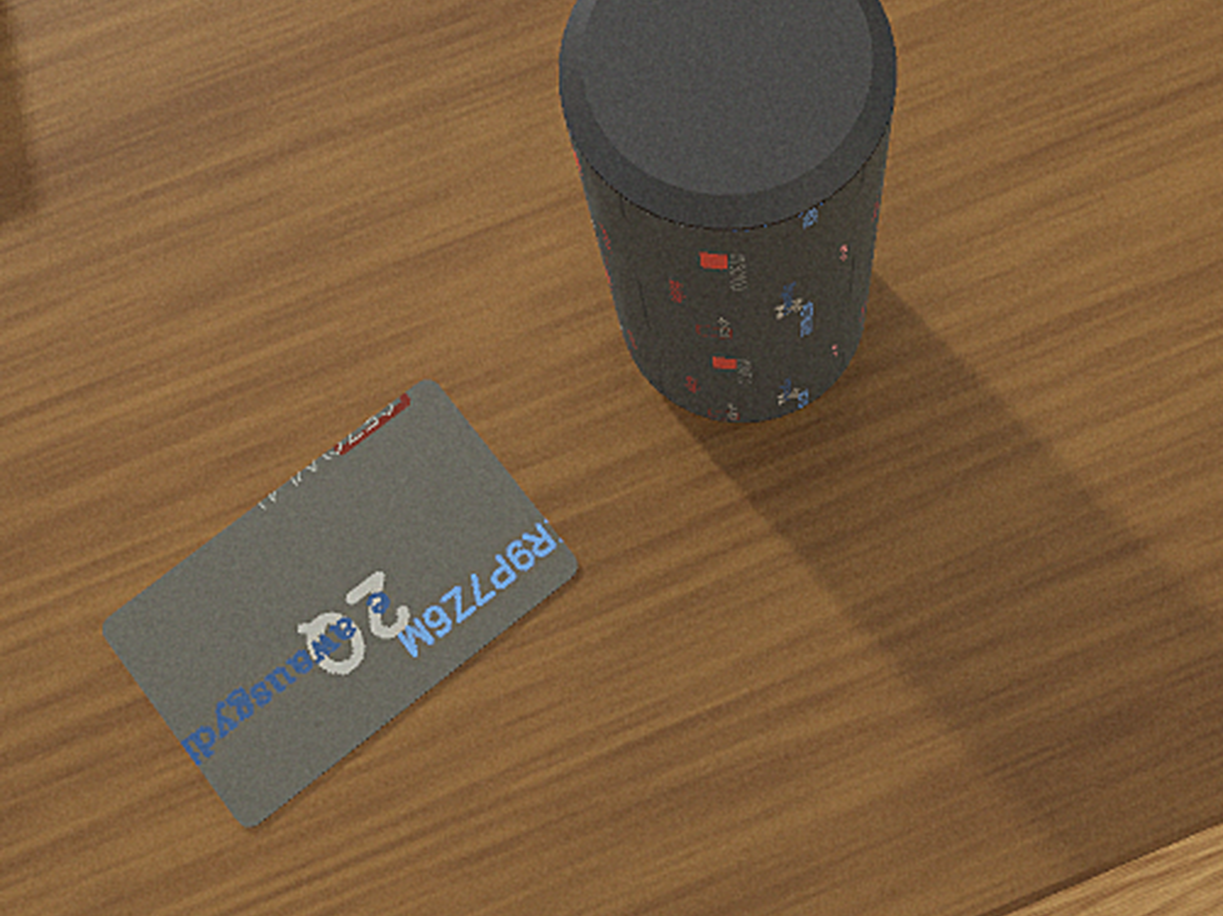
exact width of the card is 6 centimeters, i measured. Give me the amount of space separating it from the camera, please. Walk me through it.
Real size: about 6.0 cm (your figure)
Opposite edges: (264, 501), (414, 700)
Apparent size = sqrt((414 - 264)^2 + (700 - 501)^2) = 249 px
Focal length: about 2070 px
Depth = focal length * real size / apparent size = 2070 * 6.0 / 249 = 49.9 cm
